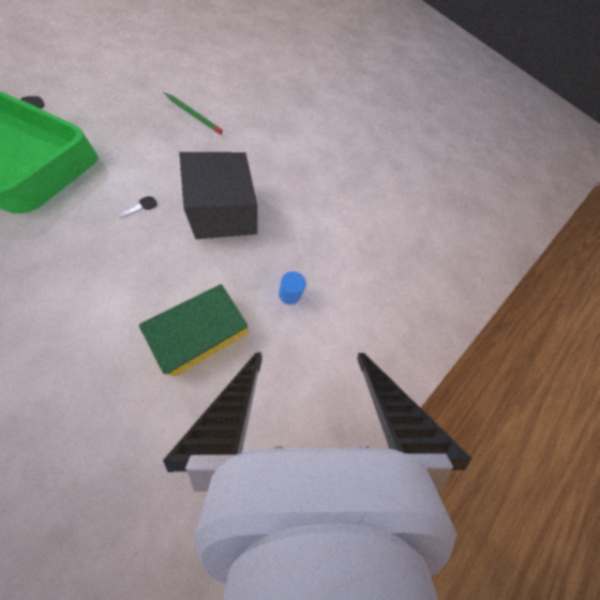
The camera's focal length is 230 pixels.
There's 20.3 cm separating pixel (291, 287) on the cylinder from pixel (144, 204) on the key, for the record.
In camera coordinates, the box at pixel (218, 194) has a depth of 23.3 cm.
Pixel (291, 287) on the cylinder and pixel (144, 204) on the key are 20.3 cm apart.
